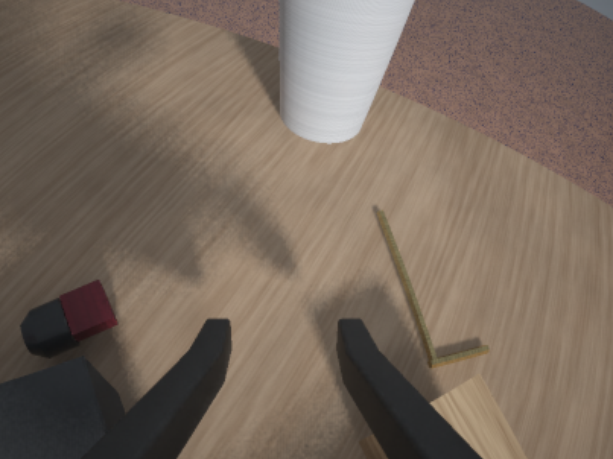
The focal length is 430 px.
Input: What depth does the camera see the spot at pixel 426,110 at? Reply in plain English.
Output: Maybe 10.7 inches.
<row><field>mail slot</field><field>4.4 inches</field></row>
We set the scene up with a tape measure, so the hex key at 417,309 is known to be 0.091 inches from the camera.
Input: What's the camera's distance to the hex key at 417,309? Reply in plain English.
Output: Roughly 7 inches. The 0.091 inches figure must have the wrong number or unit.
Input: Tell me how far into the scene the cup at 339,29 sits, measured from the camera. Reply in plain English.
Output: Maybe 6.8 inches.
